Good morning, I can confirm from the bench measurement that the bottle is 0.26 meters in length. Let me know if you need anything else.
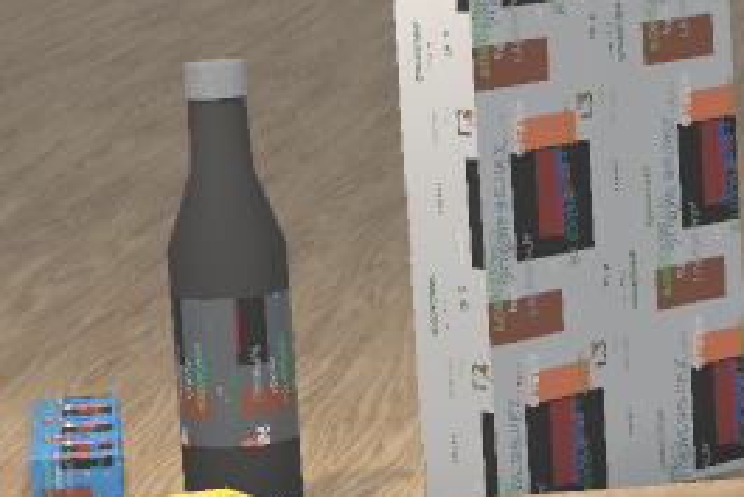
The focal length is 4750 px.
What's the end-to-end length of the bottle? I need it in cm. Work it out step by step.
Real size = 26.0 cm (as stated)
So the length is 26.0 cm.
